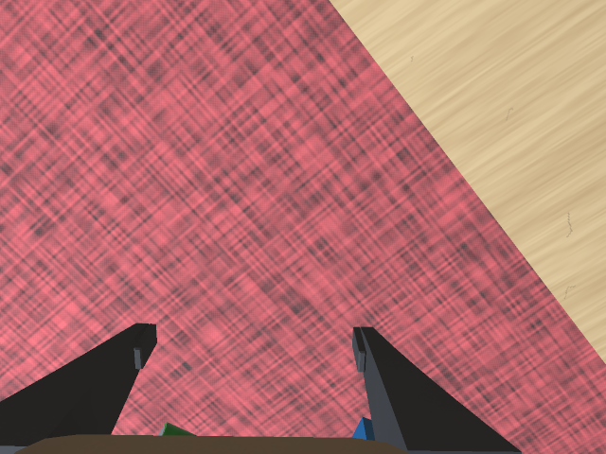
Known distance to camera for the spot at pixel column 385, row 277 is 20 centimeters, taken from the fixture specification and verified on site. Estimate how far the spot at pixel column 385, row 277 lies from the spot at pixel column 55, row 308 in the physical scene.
Straight line: 13 centimeters.

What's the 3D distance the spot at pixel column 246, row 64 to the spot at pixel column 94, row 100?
I get 6 centimeters.

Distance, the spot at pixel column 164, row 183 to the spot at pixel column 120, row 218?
I get 2 centimeters.

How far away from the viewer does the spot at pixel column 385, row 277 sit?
That's given as 20 centimeters.

